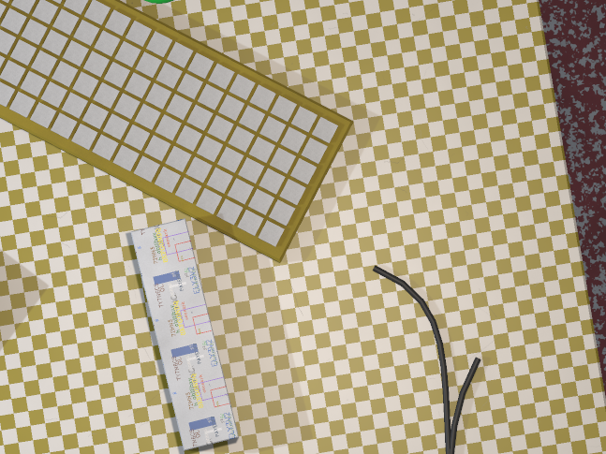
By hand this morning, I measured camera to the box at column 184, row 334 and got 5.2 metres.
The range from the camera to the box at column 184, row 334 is 5.2 metres.
